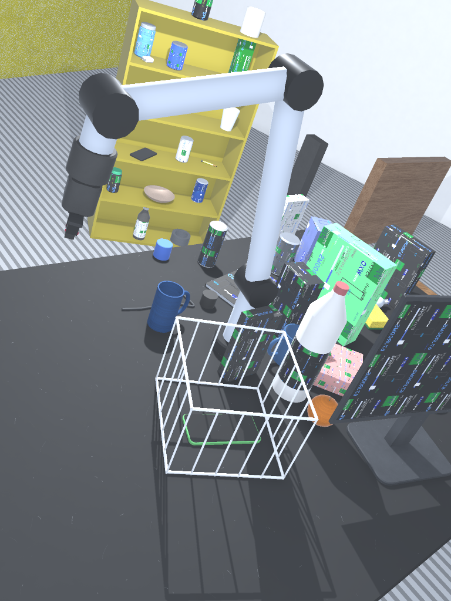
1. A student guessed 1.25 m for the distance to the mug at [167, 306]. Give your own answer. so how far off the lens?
1.4 m.
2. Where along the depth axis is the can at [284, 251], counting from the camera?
1.79 m.
